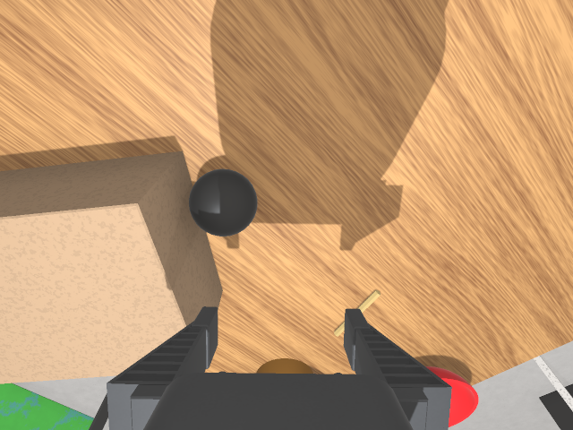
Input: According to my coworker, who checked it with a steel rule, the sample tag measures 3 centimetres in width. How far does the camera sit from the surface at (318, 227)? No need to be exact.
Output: 22 centimetres
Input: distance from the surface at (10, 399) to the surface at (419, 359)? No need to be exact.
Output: 238 centimetres
